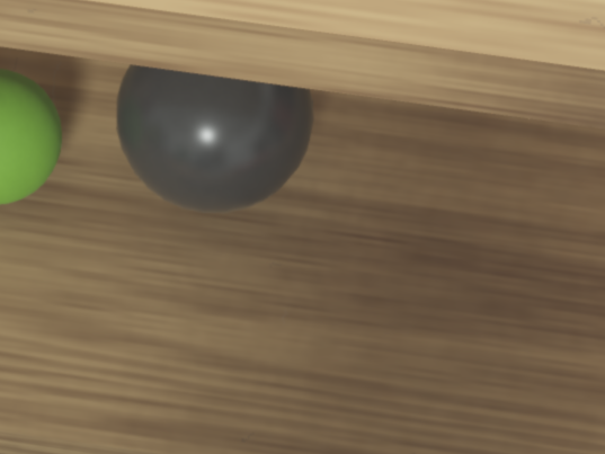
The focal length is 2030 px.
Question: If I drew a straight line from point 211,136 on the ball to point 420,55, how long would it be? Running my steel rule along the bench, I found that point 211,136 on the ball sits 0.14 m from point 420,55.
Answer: 0.14 m

